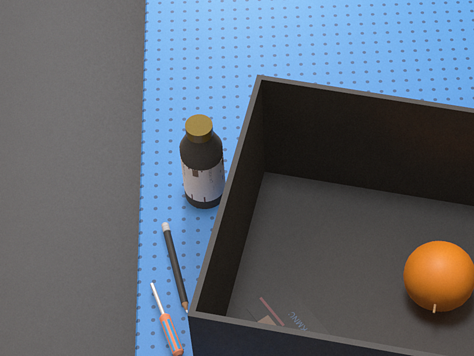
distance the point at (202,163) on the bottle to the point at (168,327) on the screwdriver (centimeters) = 18
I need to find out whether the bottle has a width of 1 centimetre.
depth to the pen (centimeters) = 137
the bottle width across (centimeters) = 5
